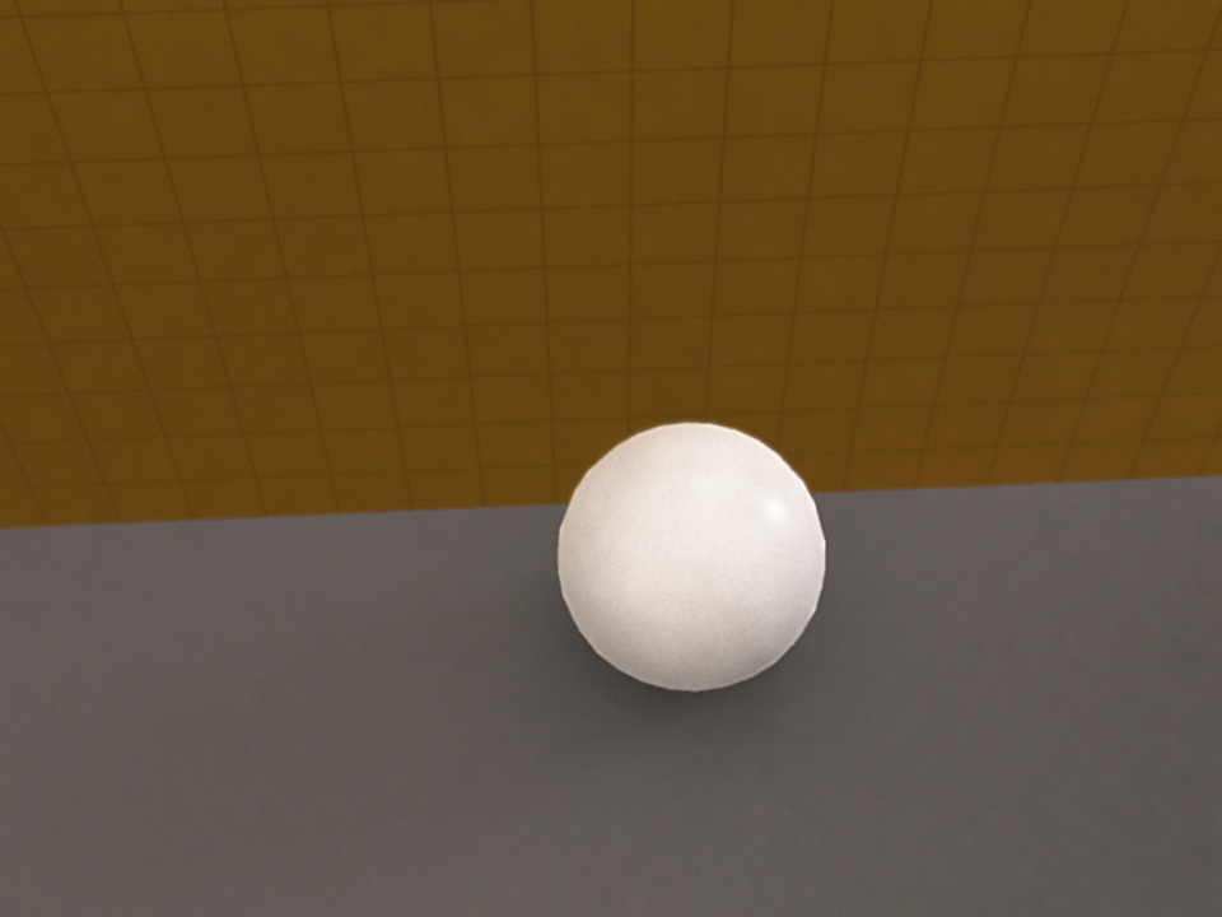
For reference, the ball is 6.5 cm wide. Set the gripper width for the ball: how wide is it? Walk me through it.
True span ~ 6.5 cm (as stated)
So the width is 6.5 cm.
